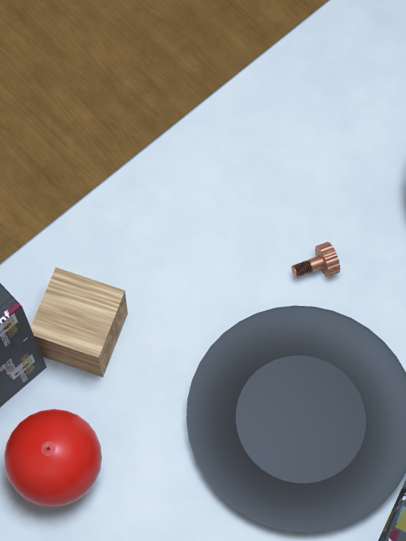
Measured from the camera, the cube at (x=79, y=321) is 88.2cm away.
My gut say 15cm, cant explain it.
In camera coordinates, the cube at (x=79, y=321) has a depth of 88.2cm.
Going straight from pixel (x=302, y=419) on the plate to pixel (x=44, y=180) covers 103.6cm.
